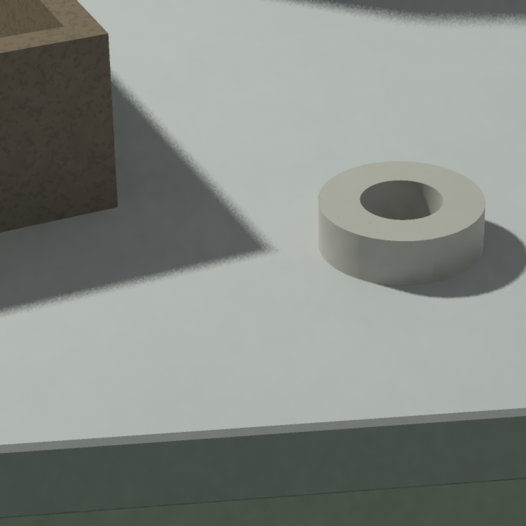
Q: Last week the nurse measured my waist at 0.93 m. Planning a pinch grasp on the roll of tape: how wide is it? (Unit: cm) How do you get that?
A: Depth ~ 79.9 cm
Opposite edges: (318, 223), (484, 223)
Size in the image = 484 - 318 = 166 px
Focal length ~ 2110 px
Actual size = depth * size in the image / focal length = 79.9 * 166 / 2110 = 6.3 cm
